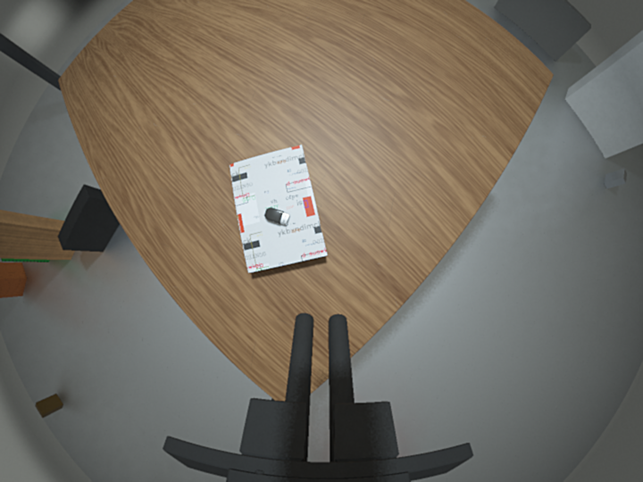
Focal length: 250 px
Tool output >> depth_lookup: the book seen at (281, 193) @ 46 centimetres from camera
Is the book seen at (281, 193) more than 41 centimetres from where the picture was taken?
yep

